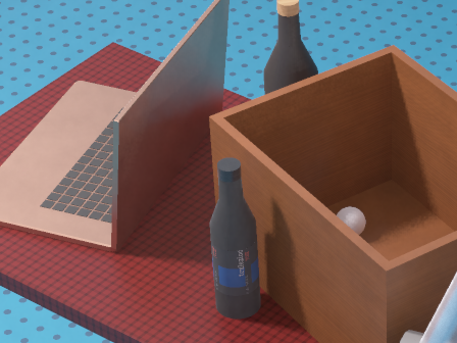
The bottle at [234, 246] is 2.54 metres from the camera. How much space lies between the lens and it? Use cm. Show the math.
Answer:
Distance from the camera ≈ 254.0 cm (as stated)
There's nothing to calculate: the depth is 254.0 cm.
